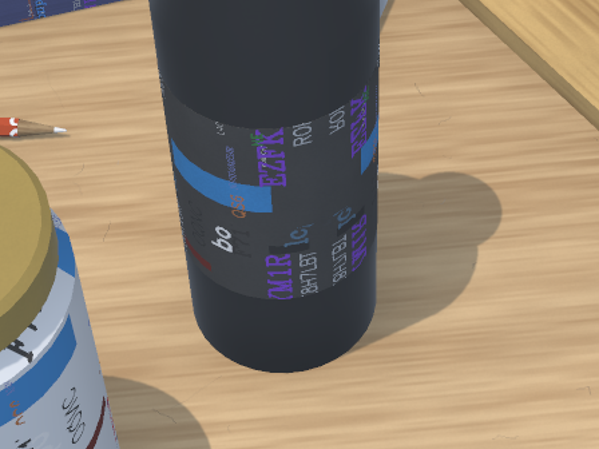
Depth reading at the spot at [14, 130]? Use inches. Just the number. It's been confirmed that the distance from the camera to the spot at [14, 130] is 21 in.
21
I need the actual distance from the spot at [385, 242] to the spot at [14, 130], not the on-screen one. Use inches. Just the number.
5.3
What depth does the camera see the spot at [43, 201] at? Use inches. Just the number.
13.7
